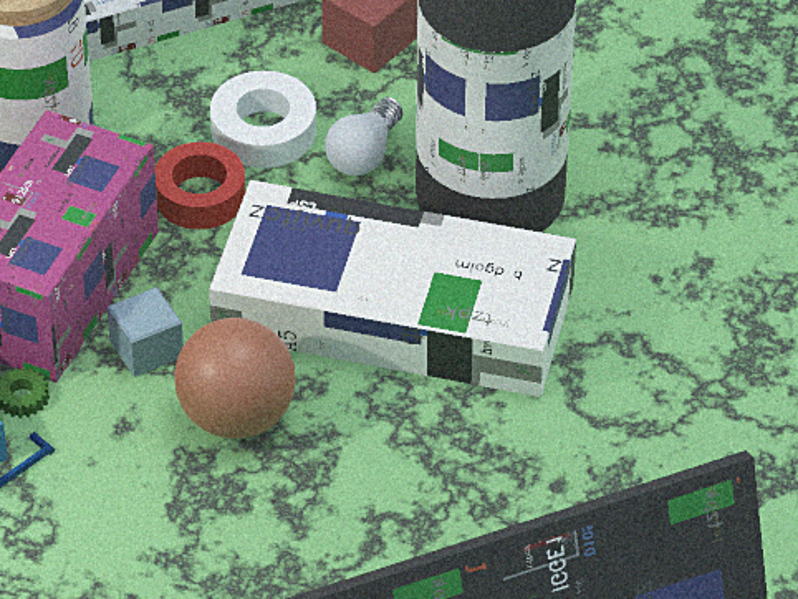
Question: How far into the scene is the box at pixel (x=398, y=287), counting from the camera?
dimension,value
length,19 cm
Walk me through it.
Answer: Physical span = 19.0 cm, as given
Edges: (222, 255), (564, 319)
Apparent span = sqrt((564 - 222)**2 + (319 - 255)**2) = 348 px
Focal length ~ 3830 px
Distance = focal length * physical span / apparent span = 3830 * 19.0 / 348 = 209.1 cm
